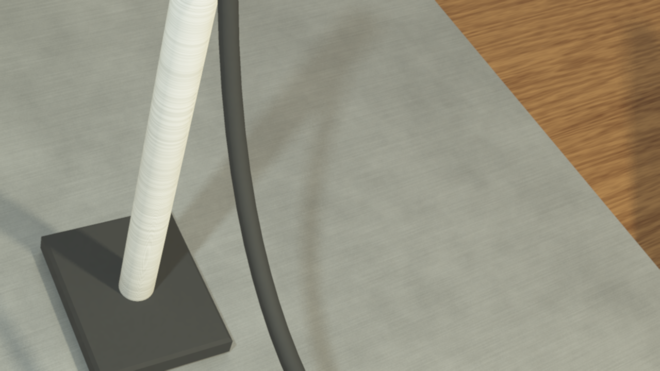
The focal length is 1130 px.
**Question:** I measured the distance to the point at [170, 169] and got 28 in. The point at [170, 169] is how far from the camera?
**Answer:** 28 in

